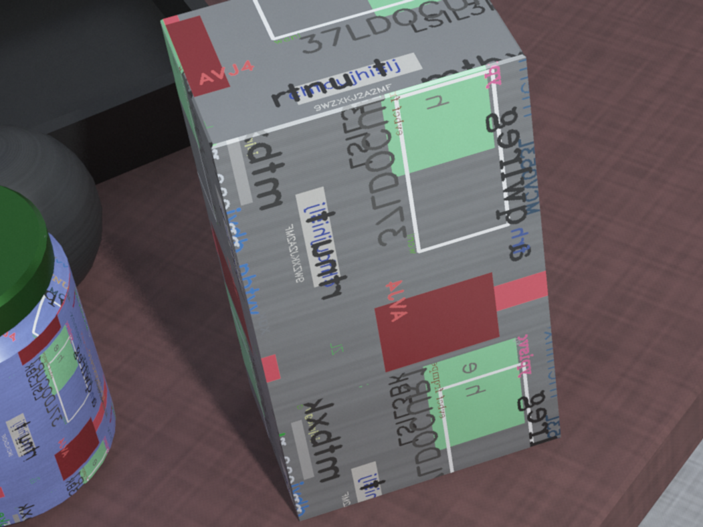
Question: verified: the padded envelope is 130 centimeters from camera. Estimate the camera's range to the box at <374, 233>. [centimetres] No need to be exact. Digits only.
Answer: 60

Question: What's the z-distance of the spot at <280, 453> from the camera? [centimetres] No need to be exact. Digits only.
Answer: 67

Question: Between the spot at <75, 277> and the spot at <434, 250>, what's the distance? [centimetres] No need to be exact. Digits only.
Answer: 19

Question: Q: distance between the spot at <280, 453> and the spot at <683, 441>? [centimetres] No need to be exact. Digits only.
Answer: 15

